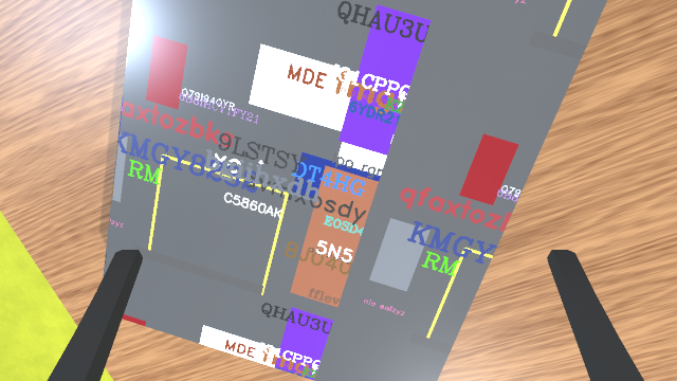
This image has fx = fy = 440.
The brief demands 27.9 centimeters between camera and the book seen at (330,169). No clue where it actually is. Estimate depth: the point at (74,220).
21.4 centimeters

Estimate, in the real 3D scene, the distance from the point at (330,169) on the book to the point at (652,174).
12.7 centimeters

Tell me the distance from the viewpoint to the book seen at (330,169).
16.8 centimeters

